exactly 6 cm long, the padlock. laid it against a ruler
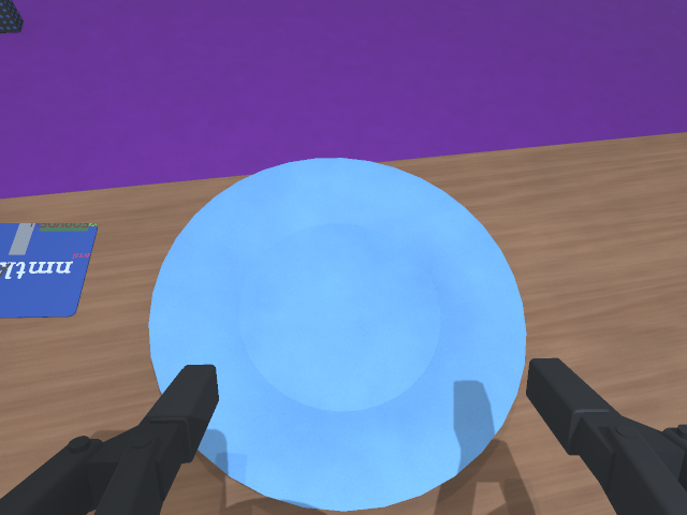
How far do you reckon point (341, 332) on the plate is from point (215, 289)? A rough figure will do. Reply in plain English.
The Euclidean distance from point (341, 332) on the plate to point (215, 289) measures 7 cm.
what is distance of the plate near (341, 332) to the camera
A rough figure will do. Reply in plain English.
The range from the camera to the plate near (341, 332) is 22 cm.
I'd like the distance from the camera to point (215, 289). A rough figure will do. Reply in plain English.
The camera sees point (215, 289) at a depth of 22 cm.
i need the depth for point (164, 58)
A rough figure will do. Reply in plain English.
Point (164, 58) sits 157 cm from the camera.
